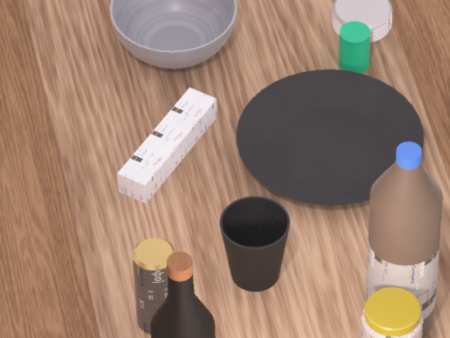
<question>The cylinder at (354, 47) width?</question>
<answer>0.04 m</answer>
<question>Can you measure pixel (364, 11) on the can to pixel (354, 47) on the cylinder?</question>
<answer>0.09 m</answer>
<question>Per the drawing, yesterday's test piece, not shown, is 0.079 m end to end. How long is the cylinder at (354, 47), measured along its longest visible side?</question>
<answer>0.07 m</answer>
